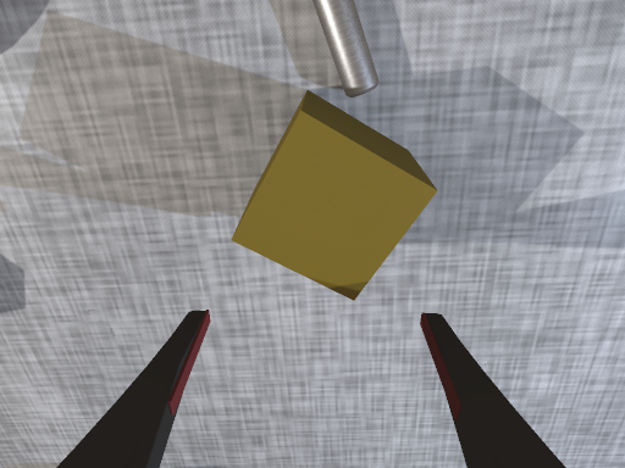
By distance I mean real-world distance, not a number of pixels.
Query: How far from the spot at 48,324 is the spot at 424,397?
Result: 16.3 cm
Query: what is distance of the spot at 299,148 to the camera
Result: 9.1 cm
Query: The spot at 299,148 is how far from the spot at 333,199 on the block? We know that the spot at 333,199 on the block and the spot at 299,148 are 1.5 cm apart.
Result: 1.5 cm
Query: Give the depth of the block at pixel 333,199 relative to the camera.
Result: 9.7 cm
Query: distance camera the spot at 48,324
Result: 16.6 cm
